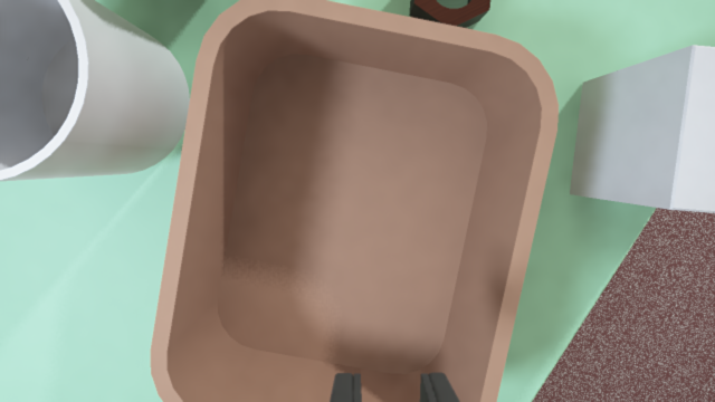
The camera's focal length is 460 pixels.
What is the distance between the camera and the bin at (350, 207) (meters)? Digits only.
0.259
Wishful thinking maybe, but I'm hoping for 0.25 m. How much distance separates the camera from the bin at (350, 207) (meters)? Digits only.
0.259
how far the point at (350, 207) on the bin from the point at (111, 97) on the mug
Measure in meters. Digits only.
0.13
